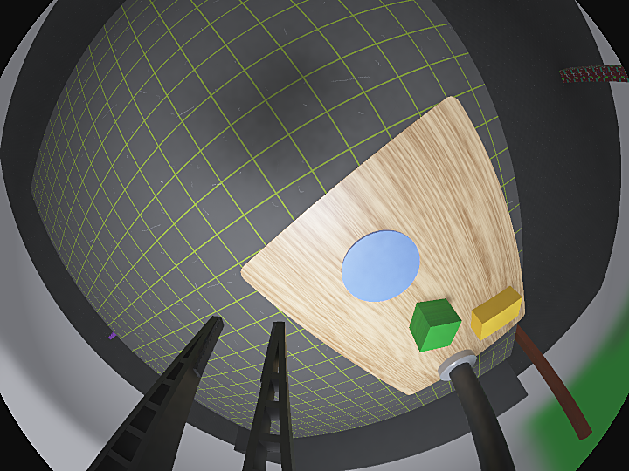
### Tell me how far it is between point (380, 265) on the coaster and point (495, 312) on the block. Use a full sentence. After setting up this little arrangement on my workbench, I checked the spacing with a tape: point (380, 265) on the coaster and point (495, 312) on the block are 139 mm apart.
Taking depth into account, point (380, 265) on the coaster and point (495, 312) on the block are 139 mm apart.

